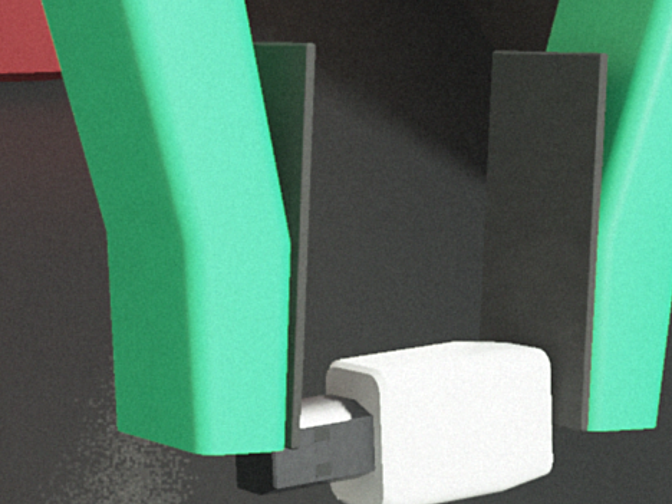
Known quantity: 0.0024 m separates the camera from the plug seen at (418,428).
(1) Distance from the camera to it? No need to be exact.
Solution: 0.0024 m can't be right. It looks like about 0.25 m.
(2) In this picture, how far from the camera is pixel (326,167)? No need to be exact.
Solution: 0.48 m
